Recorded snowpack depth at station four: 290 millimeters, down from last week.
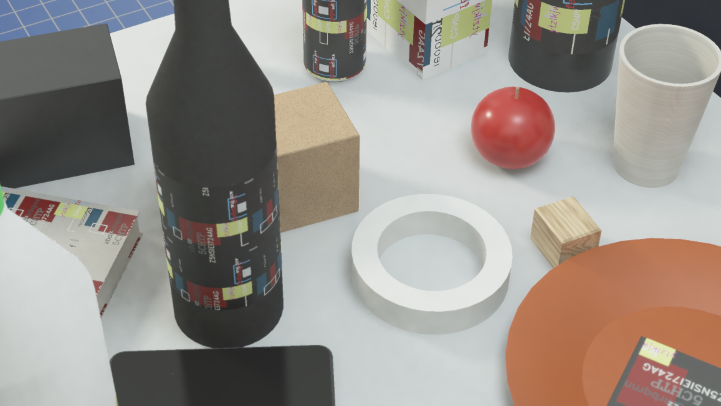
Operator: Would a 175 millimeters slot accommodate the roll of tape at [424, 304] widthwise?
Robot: Yes.
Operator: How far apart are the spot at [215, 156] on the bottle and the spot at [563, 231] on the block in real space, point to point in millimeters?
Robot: 279 millimeters.
